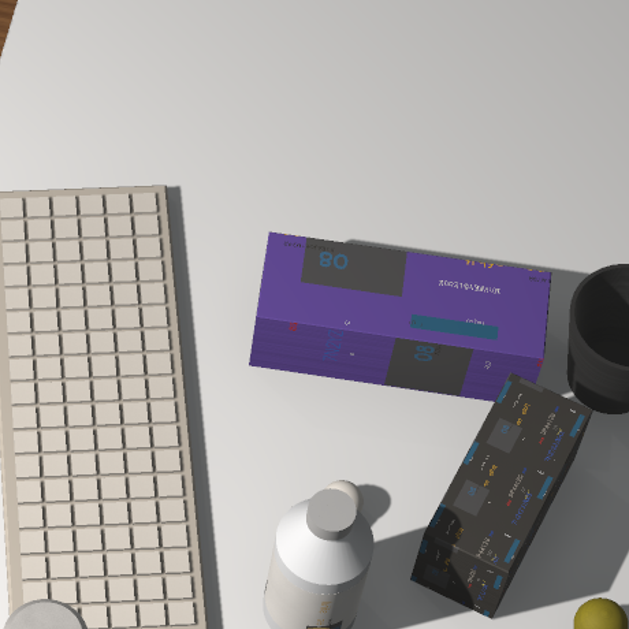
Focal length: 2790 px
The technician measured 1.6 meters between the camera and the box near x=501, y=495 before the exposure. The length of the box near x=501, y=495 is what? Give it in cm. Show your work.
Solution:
Distance = 160.0 cm (your figure)
Endpoints: (447, 597), (552, 392)
Size in pixels = √((552 − 447)² + (597 − 392)²) = 230 px
Actual size = distance × size in pixels / focal length = 160.0 × 230 / 2790 = 13.2 cm
